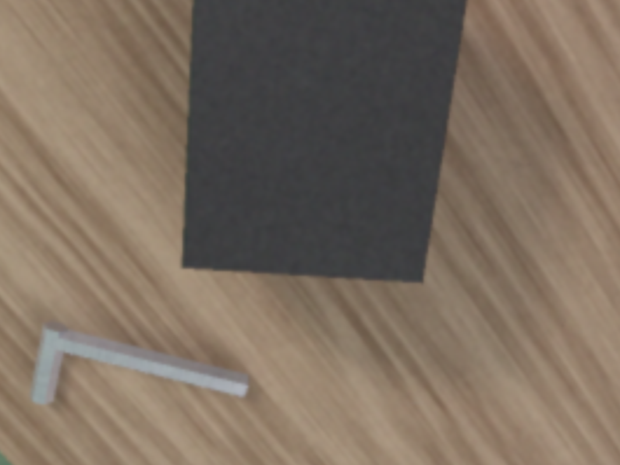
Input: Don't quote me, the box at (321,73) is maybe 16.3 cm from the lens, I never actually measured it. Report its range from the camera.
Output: About 14.3 cm.
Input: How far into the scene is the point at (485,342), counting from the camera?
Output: About 24.9 cm.
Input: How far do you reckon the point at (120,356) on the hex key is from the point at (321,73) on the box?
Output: About 13.6 cm.
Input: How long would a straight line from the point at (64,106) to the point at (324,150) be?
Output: About 11 cm.
